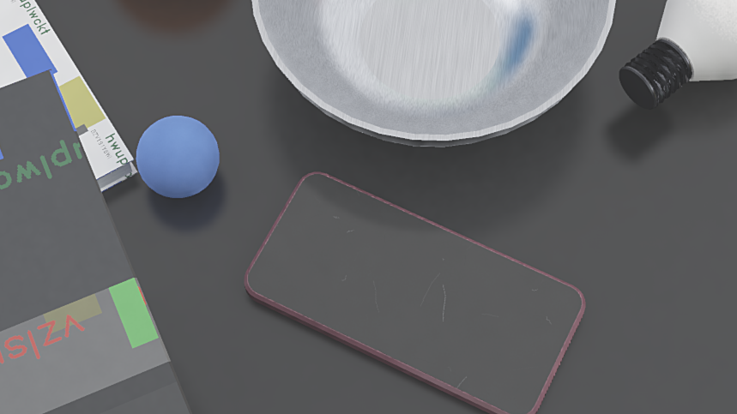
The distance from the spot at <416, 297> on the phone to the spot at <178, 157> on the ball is 0.129 meters.
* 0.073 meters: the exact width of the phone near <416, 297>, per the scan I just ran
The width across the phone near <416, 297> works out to 0.073 meters.
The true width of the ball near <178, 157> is 0.039 meters.
